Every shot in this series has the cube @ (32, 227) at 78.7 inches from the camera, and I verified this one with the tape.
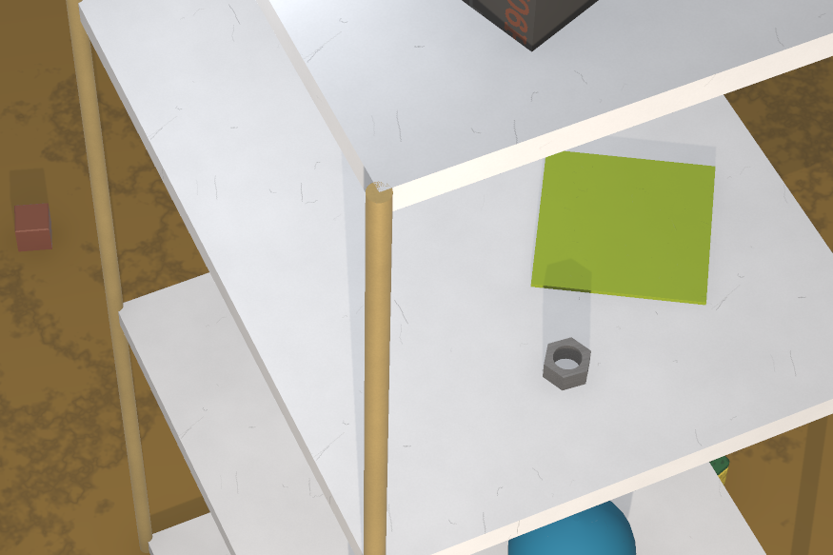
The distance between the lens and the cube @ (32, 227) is 78.7 inches.
